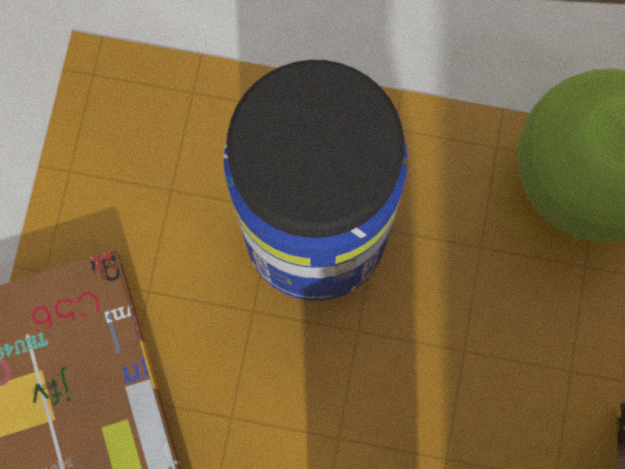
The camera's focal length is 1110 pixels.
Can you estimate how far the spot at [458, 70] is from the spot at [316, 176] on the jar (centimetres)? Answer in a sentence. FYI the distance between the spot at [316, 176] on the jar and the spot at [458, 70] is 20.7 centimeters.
Measured point to point, the spot at [316, 176] on the jar and the spot at [458, 70] are 20.7 centimeters apart.
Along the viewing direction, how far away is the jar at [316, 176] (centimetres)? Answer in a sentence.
The depth of the jar at [316, 176] is 41.1 centimeters.
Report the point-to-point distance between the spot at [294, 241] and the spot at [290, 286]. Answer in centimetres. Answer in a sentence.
The vector from the spot at [294, 241] to the spot at [290, 286] has a length of 10.2 centimeters.
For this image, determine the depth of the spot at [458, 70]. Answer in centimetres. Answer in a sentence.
The range from the camera to the spot at [458, 70] is 59.2 centimeters.
